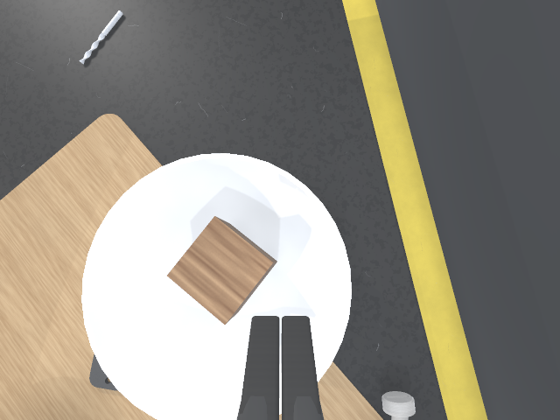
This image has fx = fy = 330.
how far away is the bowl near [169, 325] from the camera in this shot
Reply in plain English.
The bowl near [169, 325] sits about 212 millimetres away.
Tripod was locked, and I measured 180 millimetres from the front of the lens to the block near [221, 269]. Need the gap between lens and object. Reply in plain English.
It's 180 millimetres, as stated.
